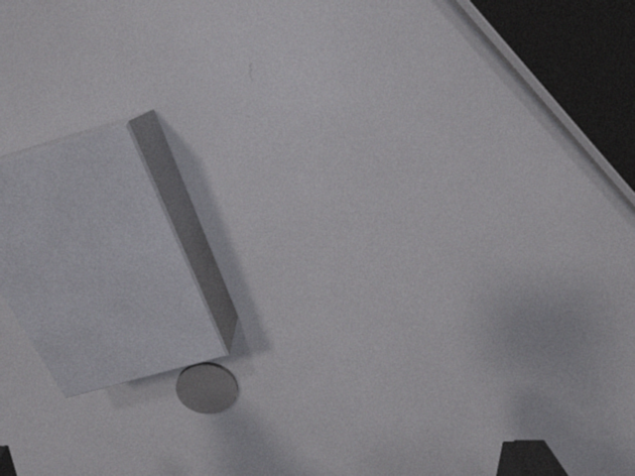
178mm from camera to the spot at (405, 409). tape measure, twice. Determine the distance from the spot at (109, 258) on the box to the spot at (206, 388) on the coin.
66mm

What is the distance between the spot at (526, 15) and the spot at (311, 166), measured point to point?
68mm

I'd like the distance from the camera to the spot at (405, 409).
178mm

